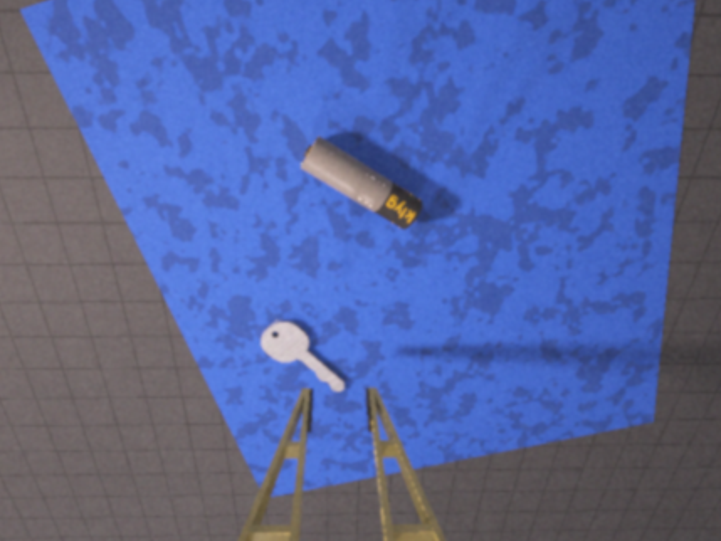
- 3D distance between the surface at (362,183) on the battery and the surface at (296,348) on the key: 9cm
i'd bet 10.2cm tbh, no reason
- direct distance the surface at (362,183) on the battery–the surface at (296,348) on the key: 9cm
